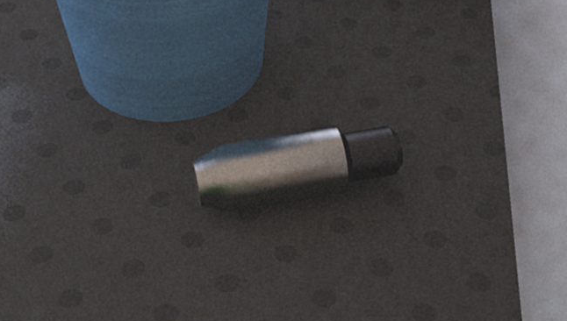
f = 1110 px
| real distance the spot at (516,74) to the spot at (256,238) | 7cm |
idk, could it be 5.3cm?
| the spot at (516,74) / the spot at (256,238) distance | 7cm |
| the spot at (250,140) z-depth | 24.8cm |
